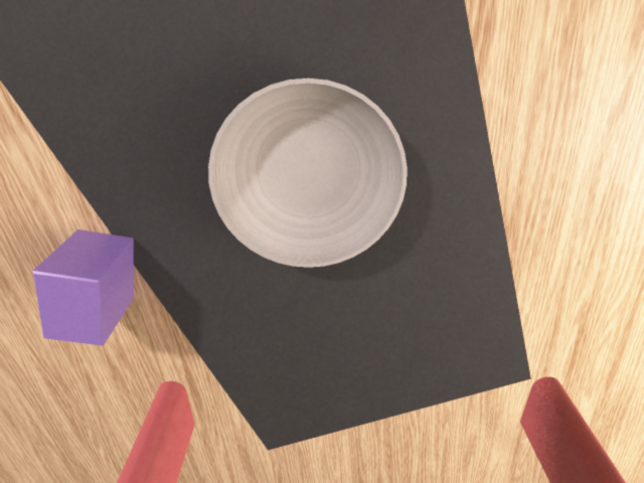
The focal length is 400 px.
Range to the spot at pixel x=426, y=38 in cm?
28.9

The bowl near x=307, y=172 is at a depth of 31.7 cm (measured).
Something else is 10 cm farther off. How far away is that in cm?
41.7

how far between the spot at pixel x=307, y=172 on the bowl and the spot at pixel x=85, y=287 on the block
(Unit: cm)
18.3

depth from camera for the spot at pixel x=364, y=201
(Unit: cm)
32.3

